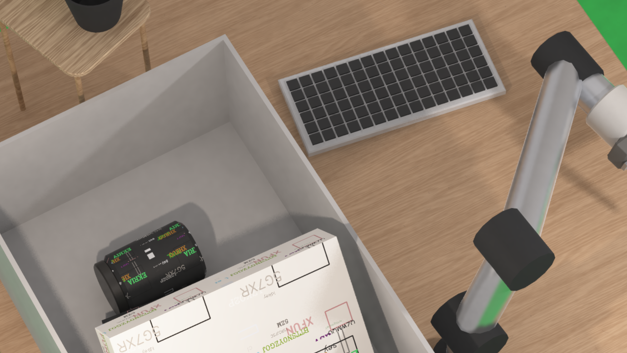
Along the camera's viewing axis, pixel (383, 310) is 2.76 metres out.
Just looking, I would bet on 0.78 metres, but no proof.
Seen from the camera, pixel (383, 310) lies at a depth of 2.76 metres.
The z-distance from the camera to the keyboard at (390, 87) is 3.07 metres.
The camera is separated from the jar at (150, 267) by 2.86 metres.
